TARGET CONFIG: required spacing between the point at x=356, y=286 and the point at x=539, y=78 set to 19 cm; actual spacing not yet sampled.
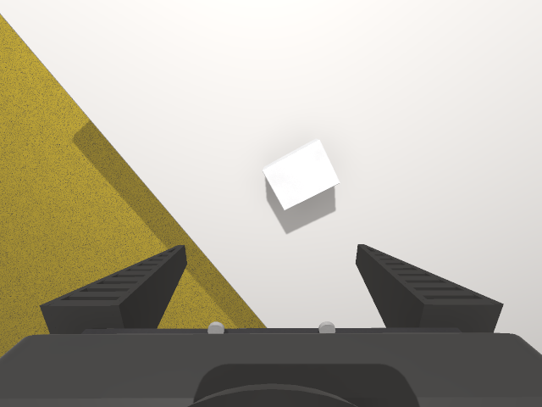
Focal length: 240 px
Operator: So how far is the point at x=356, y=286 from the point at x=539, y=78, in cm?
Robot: 28.8 cm
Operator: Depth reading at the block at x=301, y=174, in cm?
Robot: 24 cm
